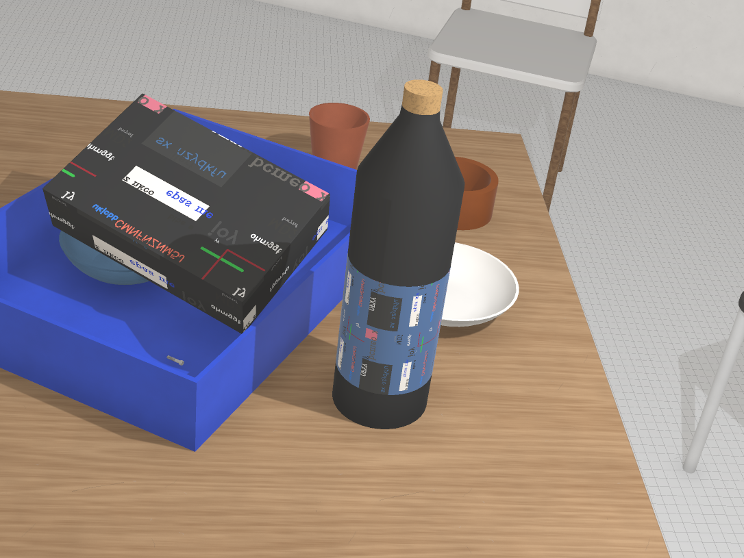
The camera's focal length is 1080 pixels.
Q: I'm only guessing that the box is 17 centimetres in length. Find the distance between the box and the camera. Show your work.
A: True size ≈ 23.3 cm
Opposite edges: (84, 148), (295, 269)
Size in pixels = √((295 - 84)² + (269 - 148)²) = 243 px
Distance from the camera = focal length × true size / size in pixels = 1080 × 23.3 / 243 = 103.6 cm
